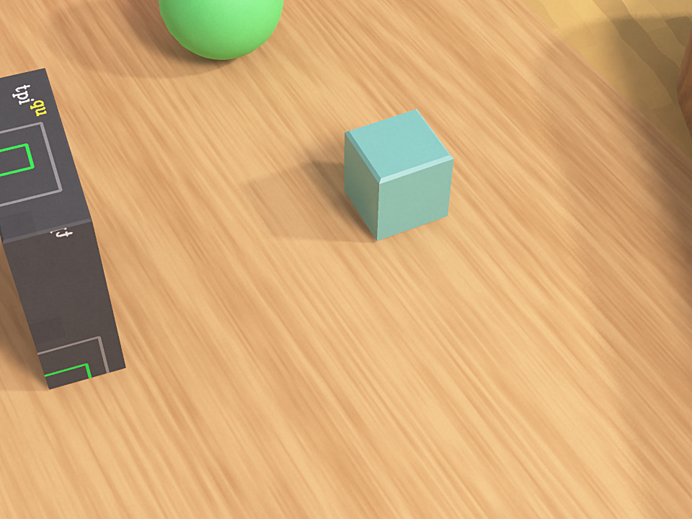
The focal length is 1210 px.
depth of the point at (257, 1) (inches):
20.8
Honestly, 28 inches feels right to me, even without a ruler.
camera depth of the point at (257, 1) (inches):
20.8
